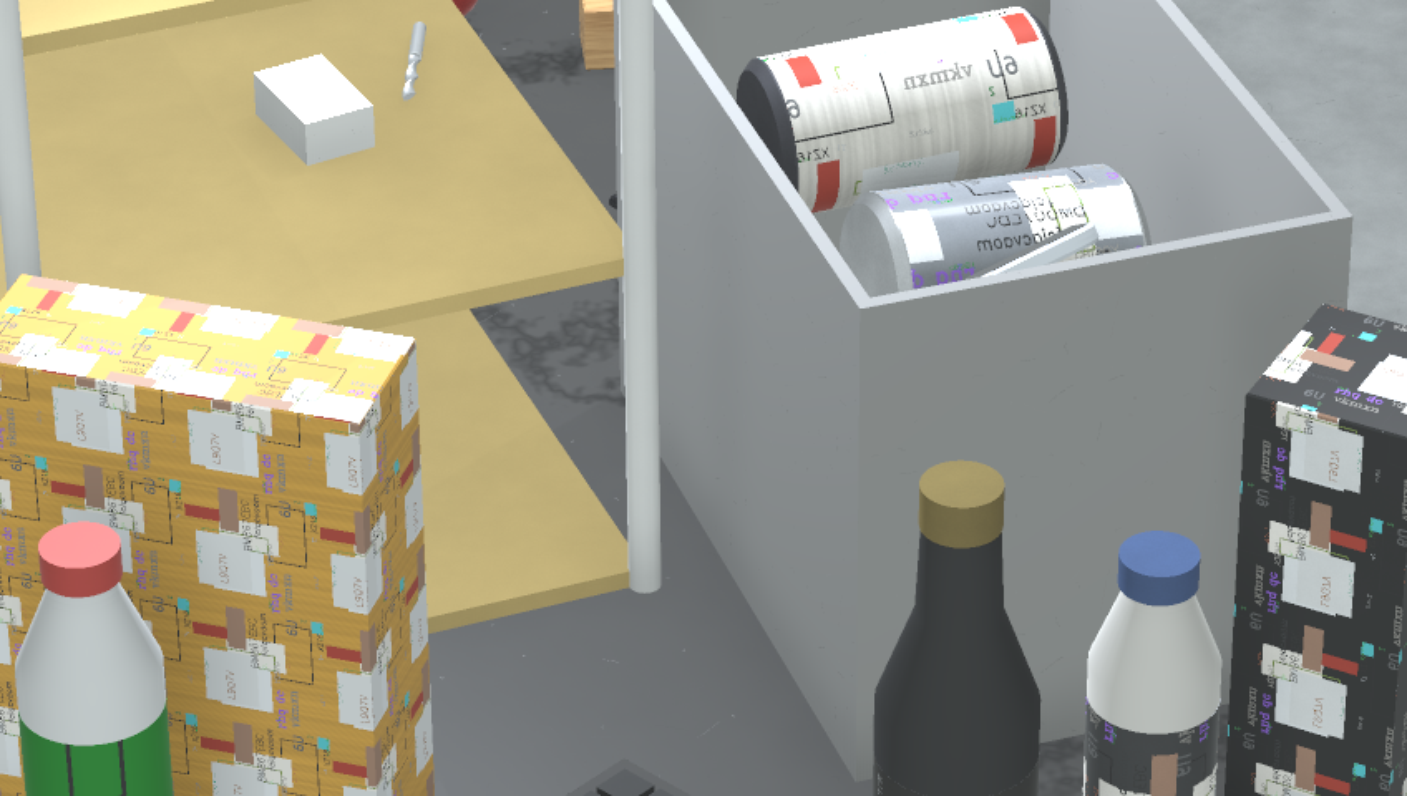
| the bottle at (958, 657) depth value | 2.02 m |
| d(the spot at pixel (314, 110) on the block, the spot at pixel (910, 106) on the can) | 0.25 m |
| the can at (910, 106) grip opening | 0.06 m |
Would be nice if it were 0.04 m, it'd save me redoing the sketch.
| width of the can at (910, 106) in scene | 0.06 m |
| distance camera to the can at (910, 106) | 2.28 m |
